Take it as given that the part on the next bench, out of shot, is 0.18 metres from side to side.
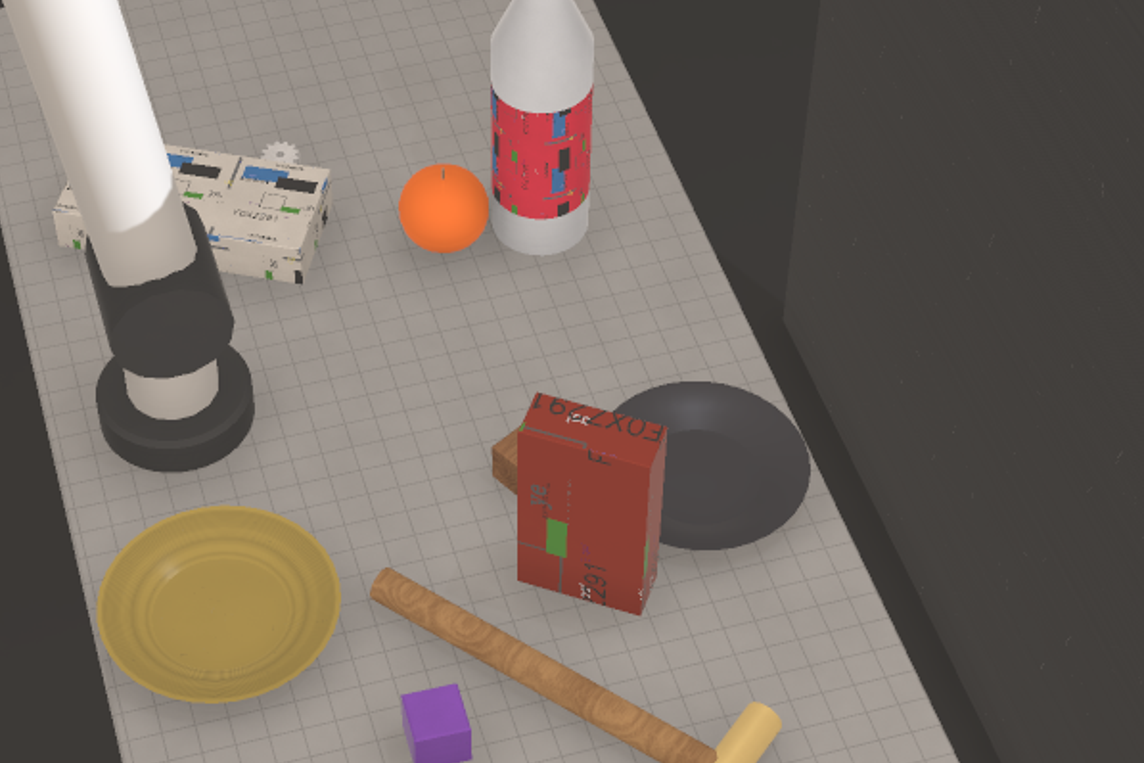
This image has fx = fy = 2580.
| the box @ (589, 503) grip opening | 0.1 metres |
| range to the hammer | 1.7 metres |
